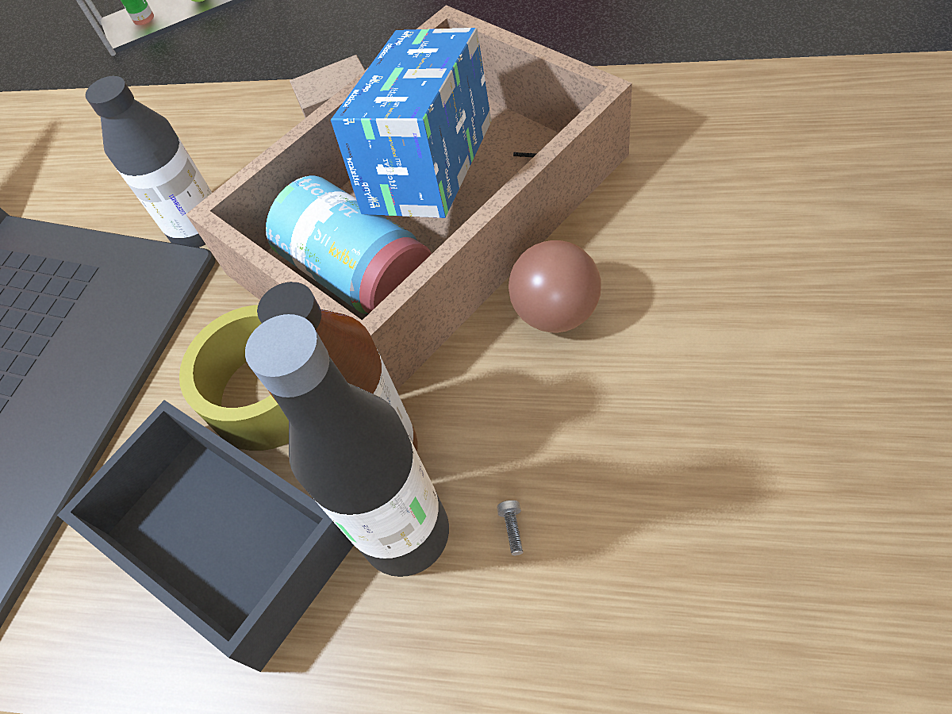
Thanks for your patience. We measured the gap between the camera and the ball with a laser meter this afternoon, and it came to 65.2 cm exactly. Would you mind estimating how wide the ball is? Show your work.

Distance from the camera ≈ 65.2 cm, as given
Edges: (508, 286), (600, 286)
Size in the image = 600 - 508 = 92 px
Focal length ≈ 750 px
True size = distance from the camera · size in the image / focal length = 65.2 · 92 / 750 = 8.0 cm
